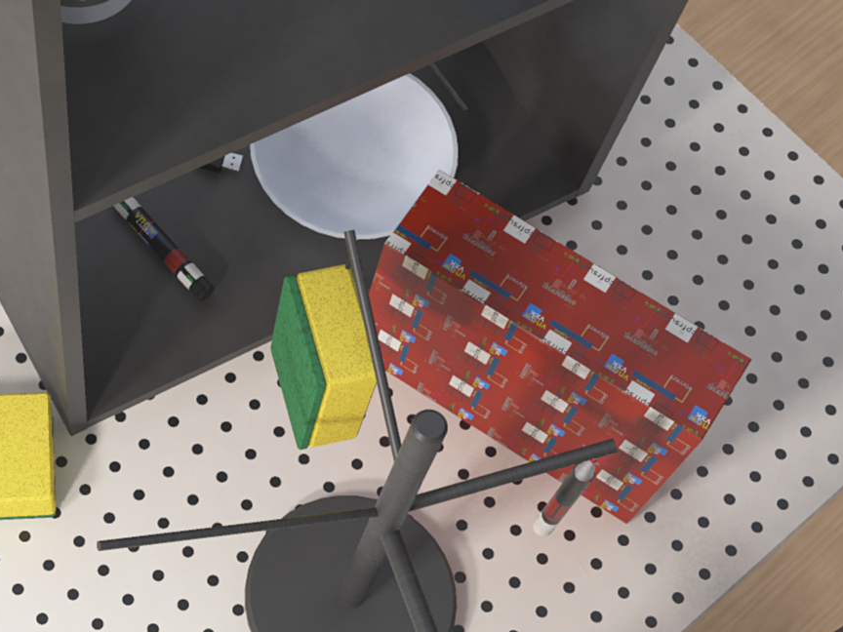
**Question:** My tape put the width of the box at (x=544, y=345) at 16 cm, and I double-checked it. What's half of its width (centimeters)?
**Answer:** 8 cm

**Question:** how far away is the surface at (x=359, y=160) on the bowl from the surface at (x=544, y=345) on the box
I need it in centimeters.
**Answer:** 19.4 cm

